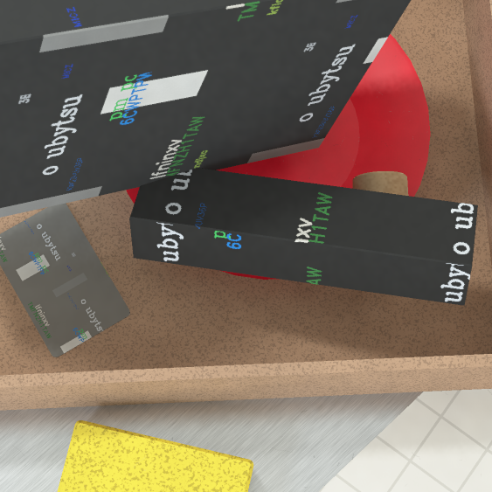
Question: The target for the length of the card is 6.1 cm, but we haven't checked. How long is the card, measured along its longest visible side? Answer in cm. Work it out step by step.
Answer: Depth ≈ 81.9 cm
Edge pixels: (25, 220), (93, 337)
Span in pixels = √((93 − 25)² + (337 − 220)²) = 135 px
Focal length ≈ 1340 px
True span = depth × span in pixels / focal length = 81.9 × 135 / 1340 = 8.3 cm
